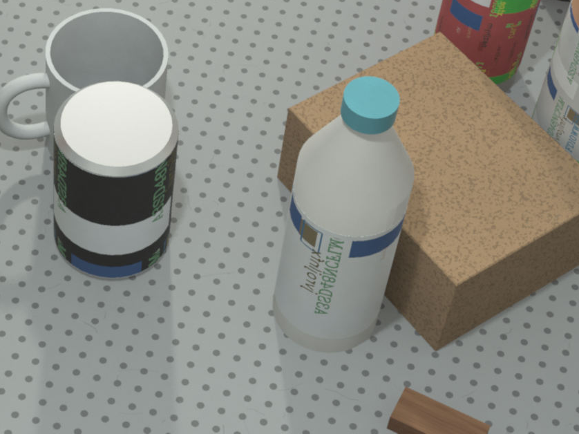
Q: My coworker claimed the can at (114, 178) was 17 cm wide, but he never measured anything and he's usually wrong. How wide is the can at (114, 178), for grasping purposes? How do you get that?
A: Depth ≈ 99.8 cm
Opposite edges: (54, 180), (174, 180)
Apparent span = 174 − 54 = 120 px
Focal length ≈ 1670 px
Actual span = depth × apparent span / focal length = 99.8 × 120 / 1670 = 7.2 cm
